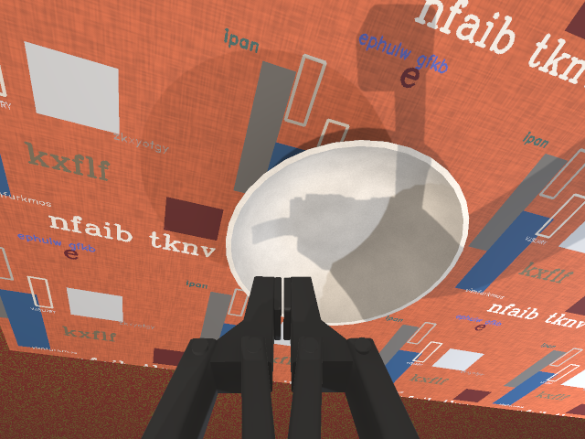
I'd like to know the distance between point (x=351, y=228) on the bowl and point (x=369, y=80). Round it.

That's roughly 9 centimetres.

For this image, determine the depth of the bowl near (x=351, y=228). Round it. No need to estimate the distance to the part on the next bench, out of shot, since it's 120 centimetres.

Depth: 21 centimetres.

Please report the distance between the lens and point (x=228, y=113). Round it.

Depth: 17 centimetres.

